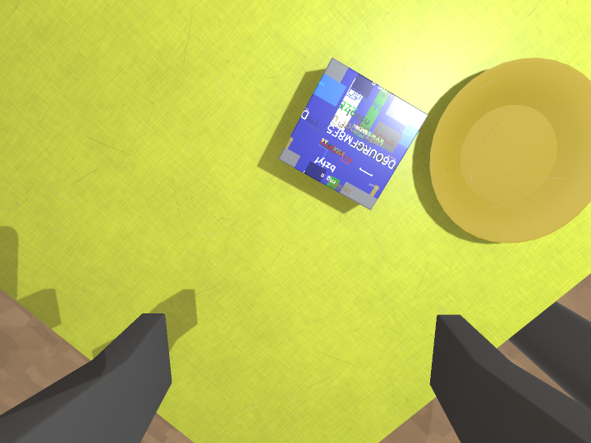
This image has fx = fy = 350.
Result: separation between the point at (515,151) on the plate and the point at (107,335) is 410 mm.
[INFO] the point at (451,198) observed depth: 293 mm.
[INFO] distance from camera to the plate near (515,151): 296 mm.
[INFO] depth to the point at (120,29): 279 mm.
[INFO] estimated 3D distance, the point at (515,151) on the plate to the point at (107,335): 410 mm.
